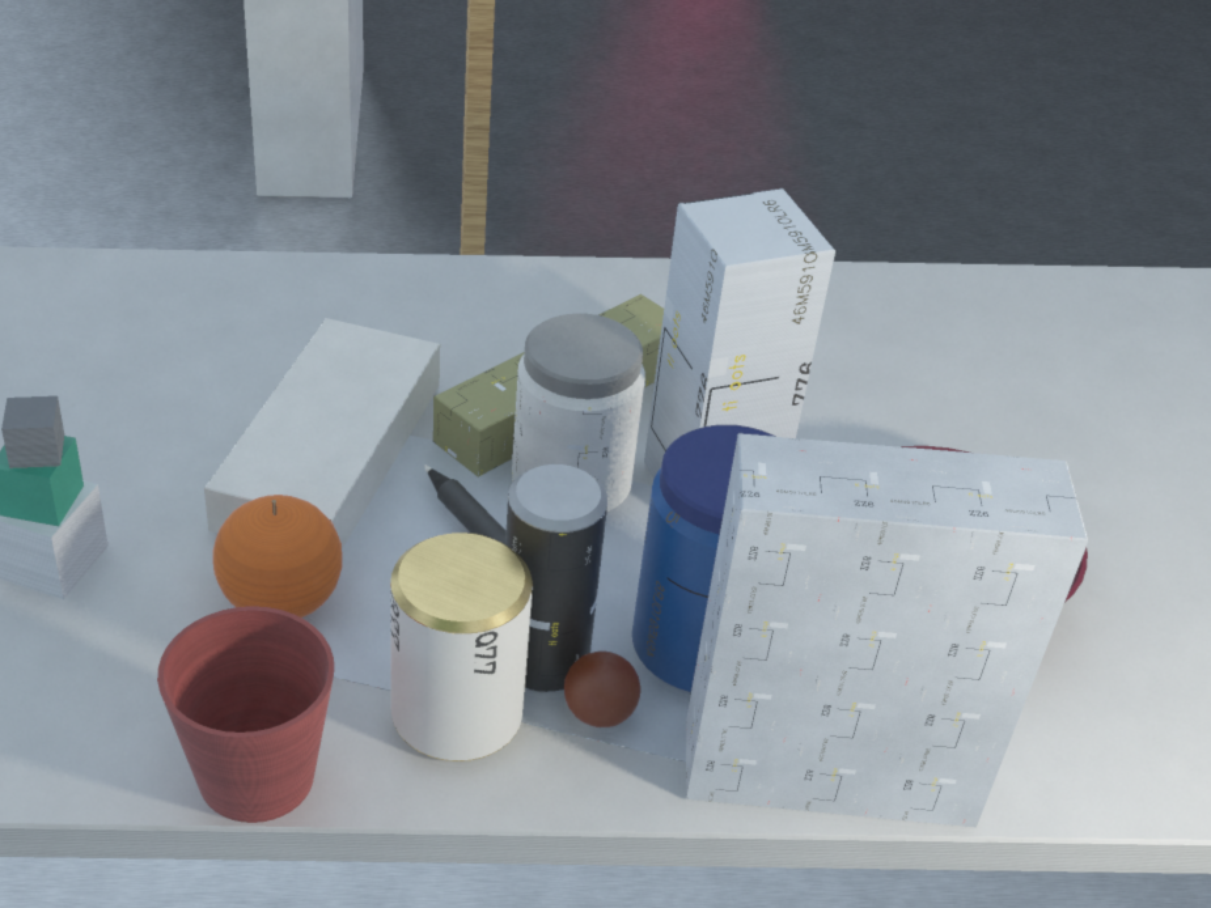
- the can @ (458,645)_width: 7.1 centimeters
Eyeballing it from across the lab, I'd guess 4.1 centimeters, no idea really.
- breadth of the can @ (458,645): 7.1 centimeters
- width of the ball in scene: 4.2 centimeters
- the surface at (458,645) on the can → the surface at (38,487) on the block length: 27.8 centimeters
